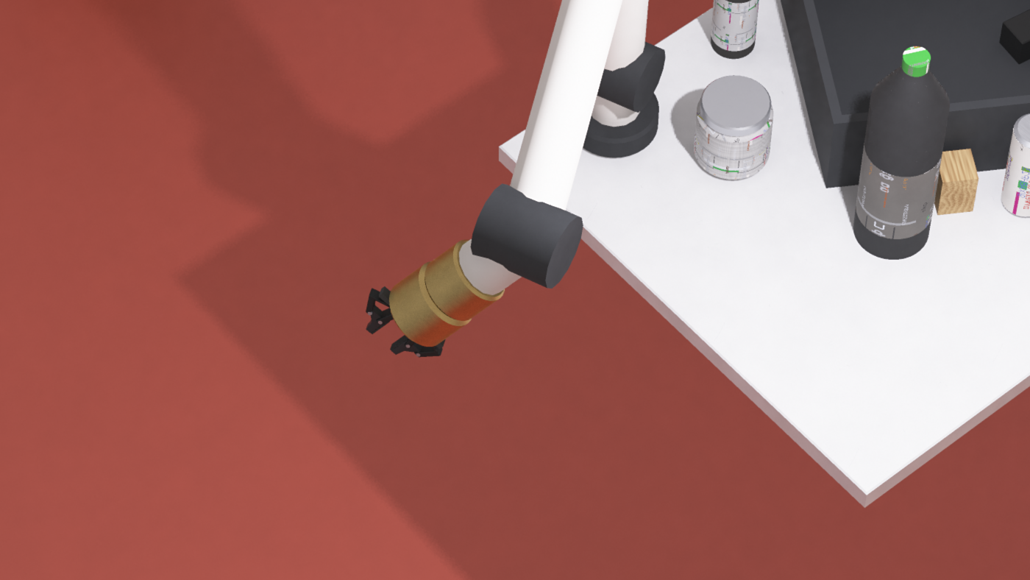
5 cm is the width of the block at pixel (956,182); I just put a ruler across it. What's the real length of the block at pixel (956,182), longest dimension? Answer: 8 cm.
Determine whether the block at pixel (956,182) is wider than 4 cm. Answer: Yes.
